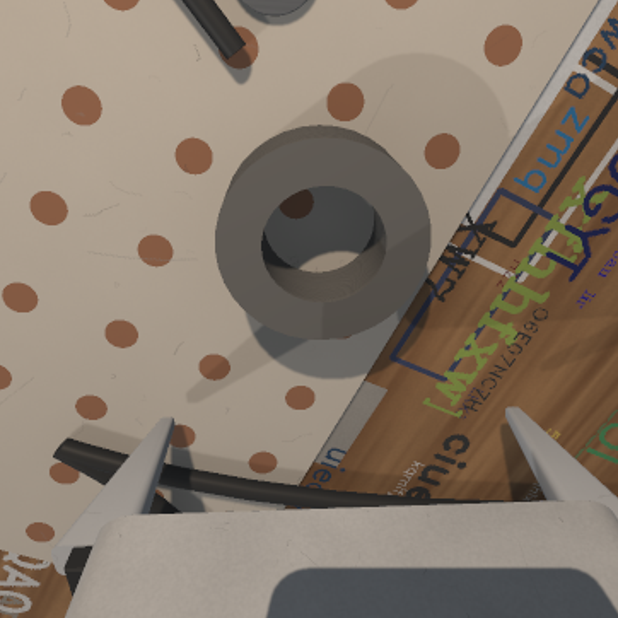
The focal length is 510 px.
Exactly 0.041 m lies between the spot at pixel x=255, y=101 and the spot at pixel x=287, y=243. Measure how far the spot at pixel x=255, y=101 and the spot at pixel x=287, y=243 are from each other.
A straight line from the spot at pixel x=255, y=101 to the spot at pixel x=287, y=243 would be 0.041 m long.
